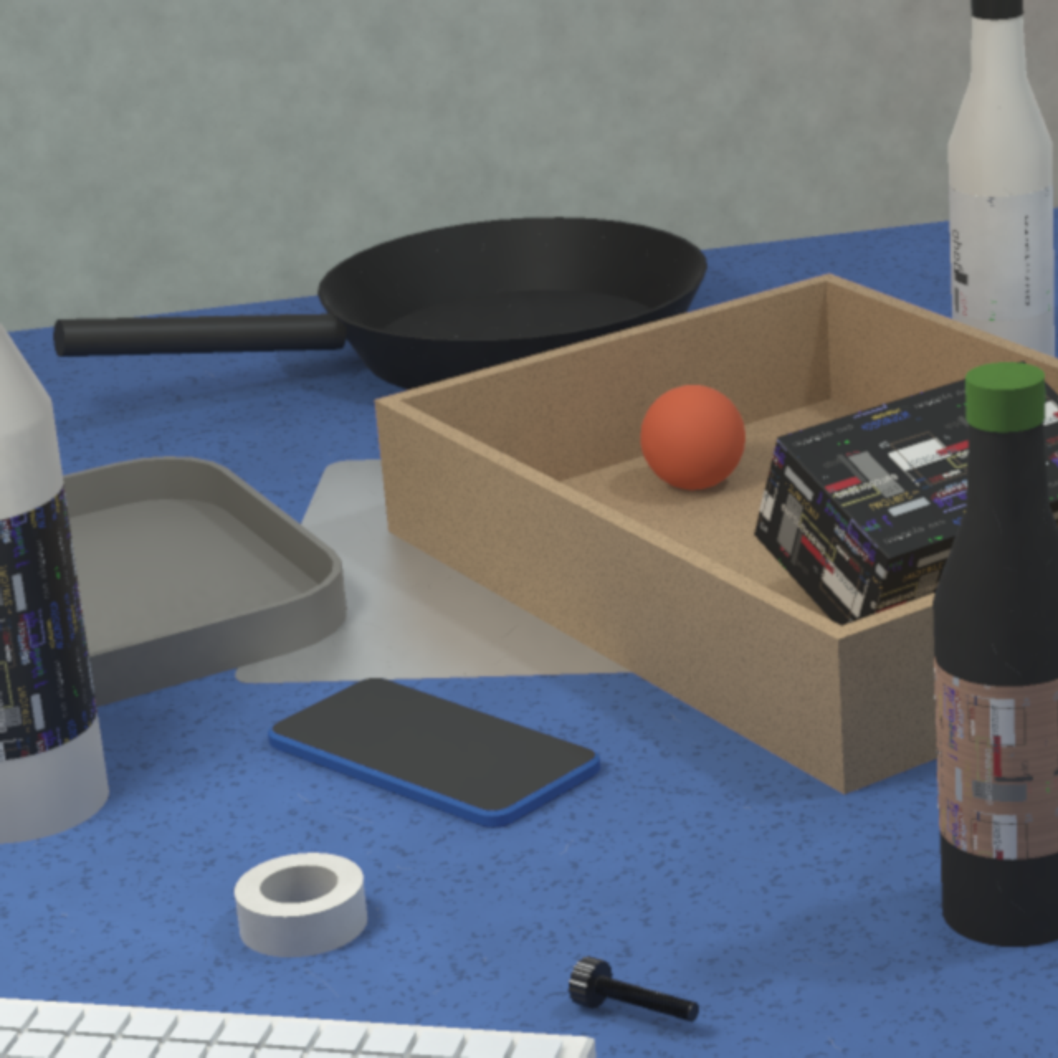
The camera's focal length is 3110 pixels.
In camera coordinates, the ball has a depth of 166 cm.
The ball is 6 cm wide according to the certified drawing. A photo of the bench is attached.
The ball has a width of 6 cm.
